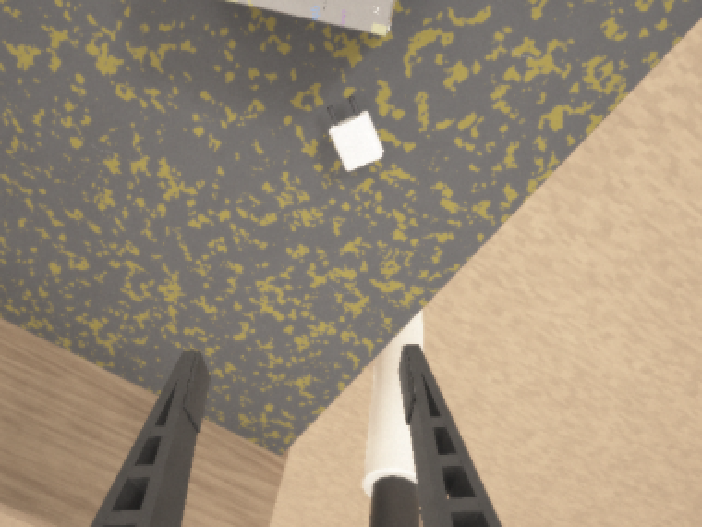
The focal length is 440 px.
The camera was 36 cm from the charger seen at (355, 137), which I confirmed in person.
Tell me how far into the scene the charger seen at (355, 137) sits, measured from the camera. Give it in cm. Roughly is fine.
36 cm

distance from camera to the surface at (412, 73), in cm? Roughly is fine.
35 cm

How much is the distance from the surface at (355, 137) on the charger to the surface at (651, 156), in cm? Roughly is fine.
119 cm

